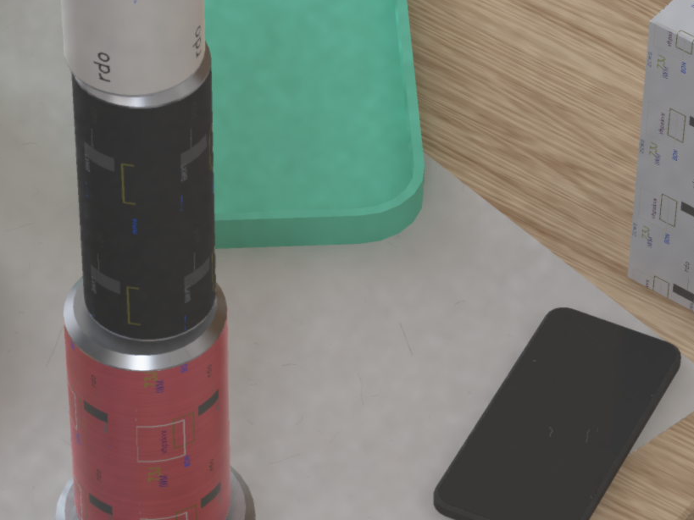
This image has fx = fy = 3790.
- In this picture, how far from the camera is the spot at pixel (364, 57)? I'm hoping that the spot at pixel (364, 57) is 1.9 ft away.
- Its depth is about 6.3 ft.
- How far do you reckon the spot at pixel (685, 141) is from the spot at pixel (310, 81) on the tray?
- They're about 0.8 ft apart.
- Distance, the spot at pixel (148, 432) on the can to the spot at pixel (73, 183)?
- Roughly 1.1 ft in a straight line.
